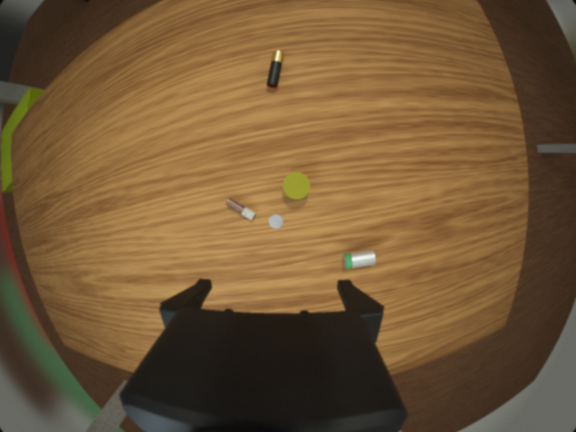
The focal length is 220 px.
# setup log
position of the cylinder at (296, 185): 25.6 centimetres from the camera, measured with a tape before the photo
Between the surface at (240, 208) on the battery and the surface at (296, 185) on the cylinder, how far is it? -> 7.7 centimetres
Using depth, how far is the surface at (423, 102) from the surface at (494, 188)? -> 19.6 centimetres
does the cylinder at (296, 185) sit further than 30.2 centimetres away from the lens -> nope
